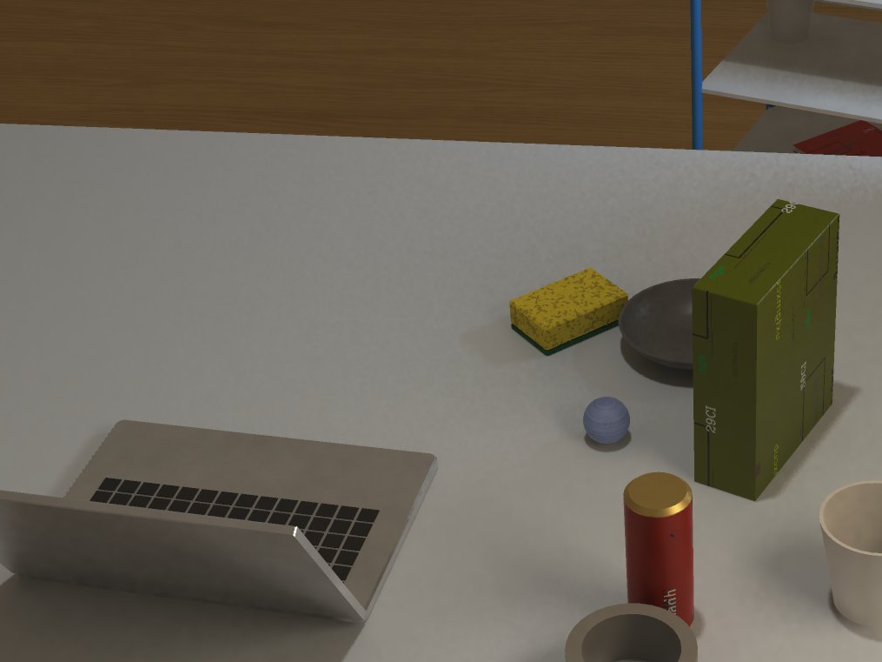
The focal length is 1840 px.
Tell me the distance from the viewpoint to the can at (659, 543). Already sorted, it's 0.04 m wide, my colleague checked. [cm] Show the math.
Actual size = 4.0 cm (from the question)
Edge pixels: (626, 550), (693, 549)
Apparent size = sqrt((693 - 626)**2 + (550 - 549)**2) = 67 px
Depth = focal length * actual size / apparent size = 1840 * 4.0 / 67 = 109.9 cm
